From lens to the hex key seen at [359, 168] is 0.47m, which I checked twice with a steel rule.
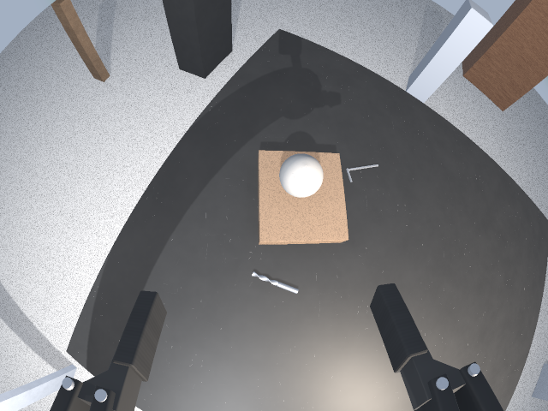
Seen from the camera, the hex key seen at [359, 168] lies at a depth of 0.47m.
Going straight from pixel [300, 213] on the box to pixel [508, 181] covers 0.7m.
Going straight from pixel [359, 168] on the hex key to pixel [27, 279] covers 1.95m.
